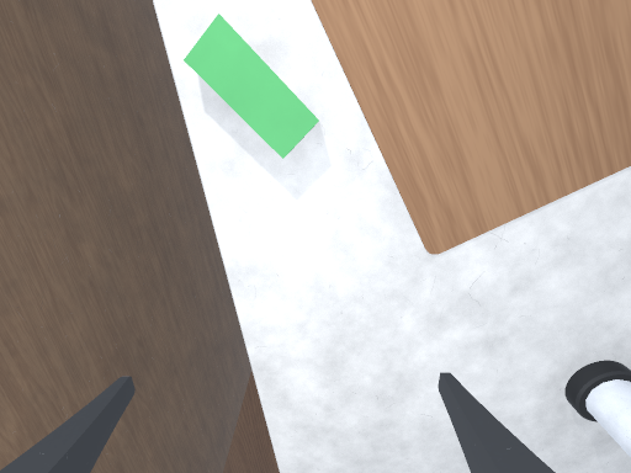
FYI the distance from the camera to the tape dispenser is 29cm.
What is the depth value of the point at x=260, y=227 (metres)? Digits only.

0.383

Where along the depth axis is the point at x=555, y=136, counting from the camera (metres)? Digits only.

0.34

